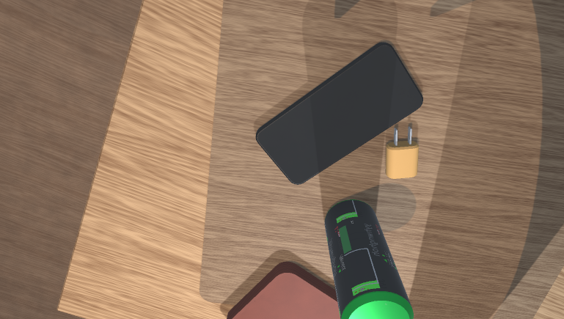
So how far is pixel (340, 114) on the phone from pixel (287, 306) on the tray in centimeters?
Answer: 24
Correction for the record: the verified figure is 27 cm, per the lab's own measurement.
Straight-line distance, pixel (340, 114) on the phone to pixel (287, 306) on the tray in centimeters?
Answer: 27
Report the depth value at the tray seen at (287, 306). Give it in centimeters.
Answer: 50.9
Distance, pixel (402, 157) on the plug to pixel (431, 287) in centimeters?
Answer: 20.6
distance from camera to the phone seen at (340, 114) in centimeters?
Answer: 39.1
